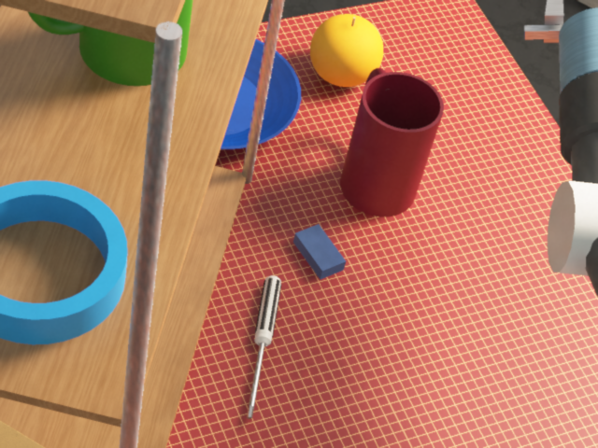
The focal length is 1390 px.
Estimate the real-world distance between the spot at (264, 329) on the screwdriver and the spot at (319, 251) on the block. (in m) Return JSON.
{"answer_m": 0.097}

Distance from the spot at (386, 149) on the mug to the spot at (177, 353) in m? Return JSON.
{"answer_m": 0.245}

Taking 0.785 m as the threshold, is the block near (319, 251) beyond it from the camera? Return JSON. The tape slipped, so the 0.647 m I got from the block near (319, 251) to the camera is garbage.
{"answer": true}

